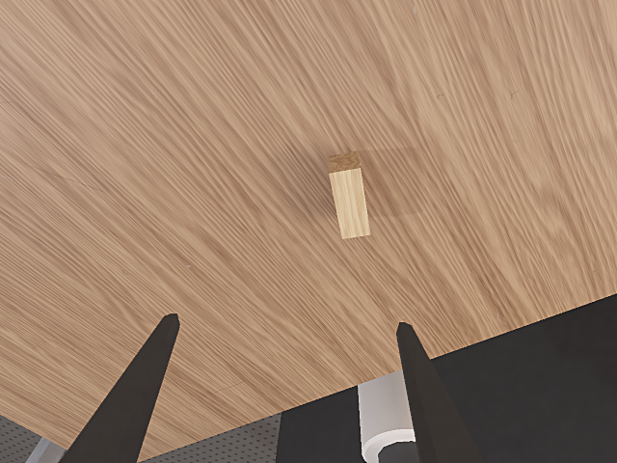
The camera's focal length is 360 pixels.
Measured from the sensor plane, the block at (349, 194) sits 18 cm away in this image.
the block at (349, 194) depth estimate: 18 cm
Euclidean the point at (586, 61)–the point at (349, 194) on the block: 12 cm
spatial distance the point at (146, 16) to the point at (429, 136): 14 cm
